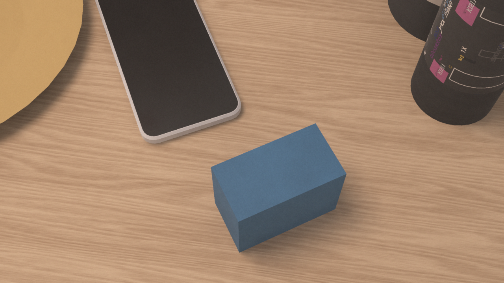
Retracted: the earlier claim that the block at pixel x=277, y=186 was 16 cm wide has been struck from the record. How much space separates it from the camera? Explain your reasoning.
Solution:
Physical size ≈ 8.1 cm
Opposite edges: (219, 212), (337, 158)
Apparent size = √((337 − 219)² + (212 − 158)²) = 130 px
Focal length ≈ 620 px
Depth = focal length × physical size / apparent size = 620 × 8.1 / 130 = 38.6 cm
